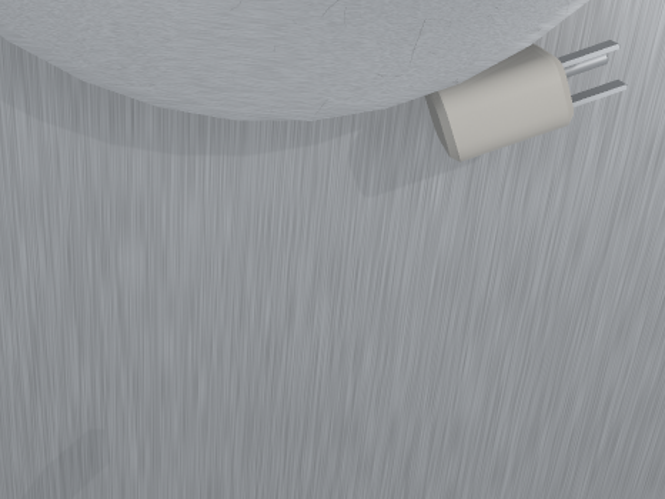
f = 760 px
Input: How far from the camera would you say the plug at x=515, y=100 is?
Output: approx. 8.4 inches
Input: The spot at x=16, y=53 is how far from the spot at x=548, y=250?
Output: approx. 7.5 inches
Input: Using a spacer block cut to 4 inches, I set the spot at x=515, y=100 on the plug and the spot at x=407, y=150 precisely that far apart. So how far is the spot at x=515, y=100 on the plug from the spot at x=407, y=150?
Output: 4 inches
